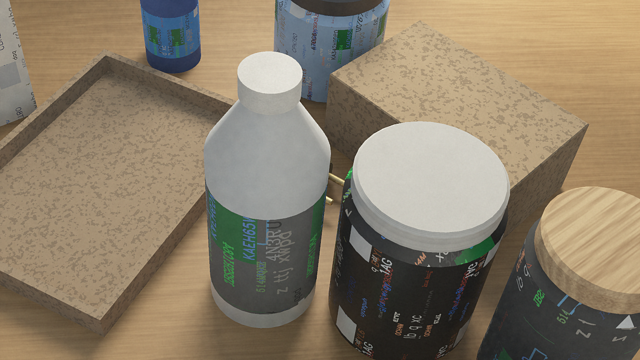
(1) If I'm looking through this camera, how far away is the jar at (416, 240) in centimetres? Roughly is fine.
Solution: 37
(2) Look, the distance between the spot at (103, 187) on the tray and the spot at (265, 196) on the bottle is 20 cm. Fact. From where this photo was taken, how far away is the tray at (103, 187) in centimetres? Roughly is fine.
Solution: 56
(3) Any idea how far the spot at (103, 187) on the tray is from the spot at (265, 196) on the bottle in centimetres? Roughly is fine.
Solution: 20
